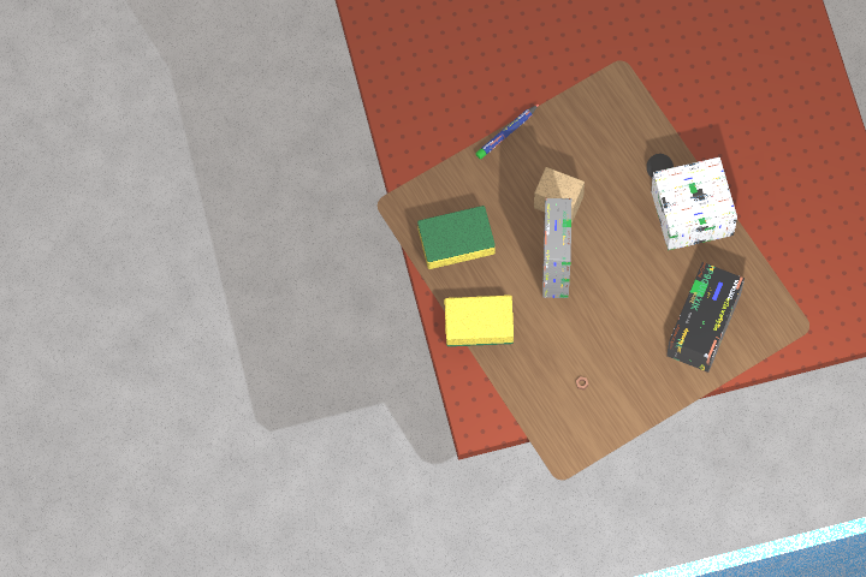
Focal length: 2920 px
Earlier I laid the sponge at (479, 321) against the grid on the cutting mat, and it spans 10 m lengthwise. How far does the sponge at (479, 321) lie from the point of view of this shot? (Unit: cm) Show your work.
10 m can't be right, so I'll go by the picture.
True size ≈ 9.6 cm
Endpoints: (445, 322), (512, 319)
Size in pixels = sqrt((512 - 445)^2 + (322 - 319)^2) = 67 px
Depth = focal length * true size / size in pixels = 2920 * 9.6 / 67 = 418.4 cm
